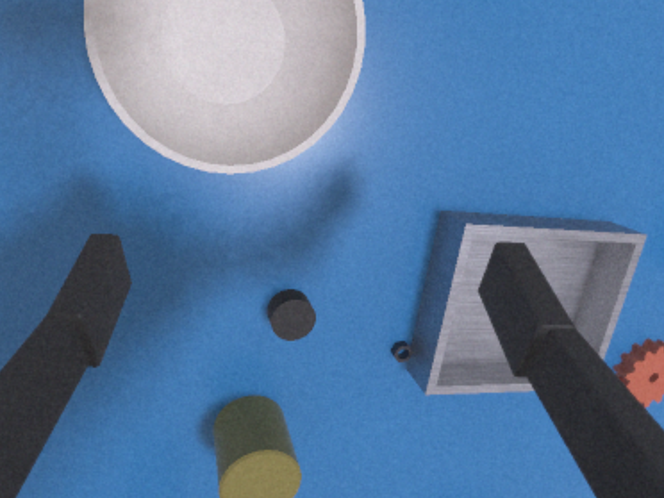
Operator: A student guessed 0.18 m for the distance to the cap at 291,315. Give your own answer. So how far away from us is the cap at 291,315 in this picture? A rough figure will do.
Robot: Around 0.22 m.
